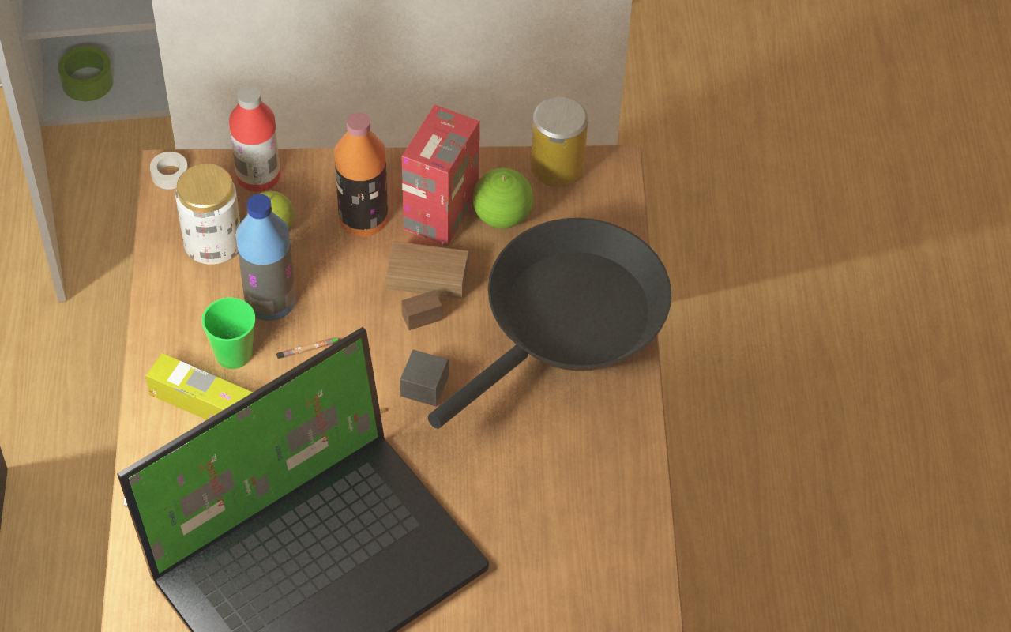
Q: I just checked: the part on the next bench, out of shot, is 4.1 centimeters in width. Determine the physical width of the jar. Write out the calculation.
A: Distance from the camera ≈ 276.7 cm
Edge pixels: (180, 218), (238, 209)
Size in the image = sqrt((238 - 180)^2 + (218 - 209)^2) = 59 px
Focal length ≈ 2130 px
Actual size = distance from the camera * size in the image / focal length = 276.7 * 59 / 2130 = 7.7 cm
